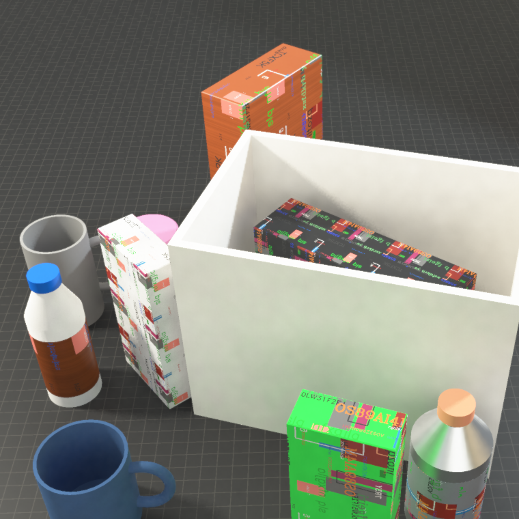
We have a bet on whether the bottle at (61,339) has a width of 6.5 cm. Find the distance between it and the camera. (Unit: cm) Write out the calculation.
Actual span ~ 5.4 cm
Endpoints: (32, 343), (87, 326)
Span in the image = sqrt((87 - 32)**2 + (343 - 326)**2) = 58 px
Focal length ~ 850 px
Depth = focal length * actual span / span in the image = 850 * 5.4 / 58 = 79.1 cm
